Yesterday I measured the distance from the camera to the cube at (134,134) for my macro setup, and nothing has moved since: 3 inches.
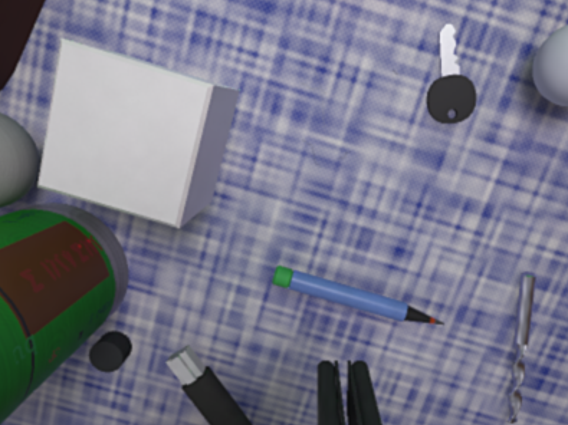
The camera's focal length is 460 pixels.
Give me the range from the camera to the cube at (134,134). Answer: 3 inches.
